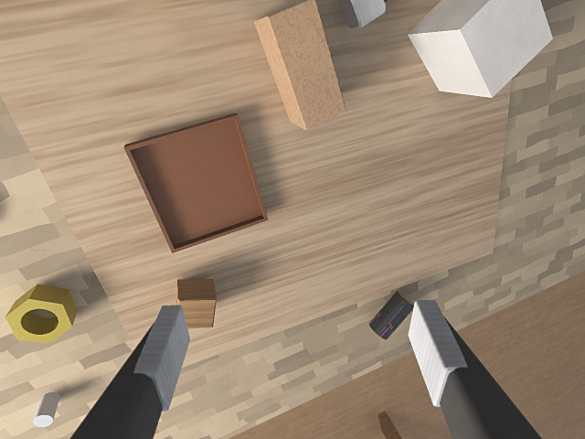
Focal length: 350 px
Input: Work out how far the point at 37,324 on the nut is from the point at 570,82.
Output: 54.5 cm or so.
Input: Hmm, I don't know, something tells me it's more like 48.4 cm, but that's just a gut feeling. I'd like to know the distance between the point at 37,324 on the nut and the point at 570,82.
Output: Just about 54.5 cm.
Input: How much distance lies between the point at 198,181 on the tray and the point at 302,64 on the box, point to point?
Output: It comes to 11.9 cm.
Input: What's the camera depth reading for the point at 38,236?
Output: Around 26.6 cm.
